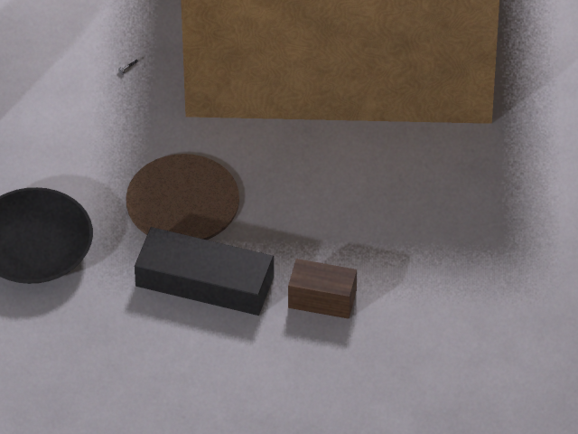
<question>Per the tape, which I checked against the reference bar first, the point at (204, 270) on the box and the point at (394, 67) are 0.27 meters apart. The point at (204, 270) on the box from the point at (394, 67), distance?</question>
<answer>0.27 meters.</answer>
